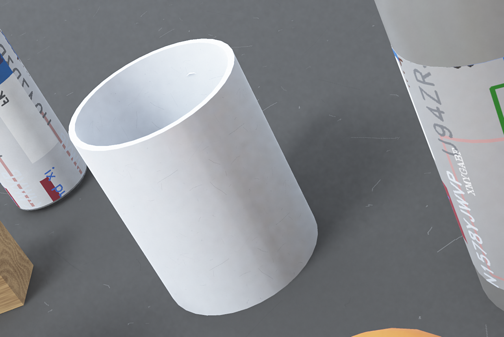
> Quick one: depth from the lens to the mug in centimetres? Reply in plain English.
38 cm.
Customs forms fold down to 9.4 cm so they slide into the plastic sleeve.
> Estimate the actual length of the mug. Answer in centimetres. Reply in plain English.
I'd put the mug at 13.1 cm.
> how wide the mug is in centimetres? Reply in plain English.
Maybe 7.9 cm.
